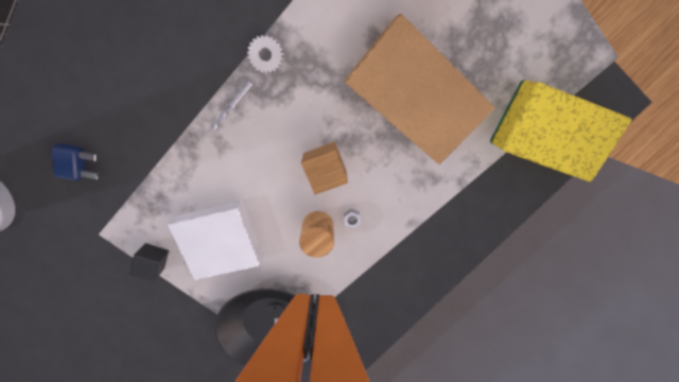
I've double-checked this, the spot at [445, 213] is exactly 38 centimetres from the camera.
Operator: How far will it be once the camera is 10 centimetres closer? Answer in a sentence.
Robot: That comes to 28 centimetres.
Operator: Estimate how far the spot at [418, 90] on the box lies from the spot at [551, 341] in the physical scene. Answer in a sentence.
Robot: It comes to 45.5 centimetres.
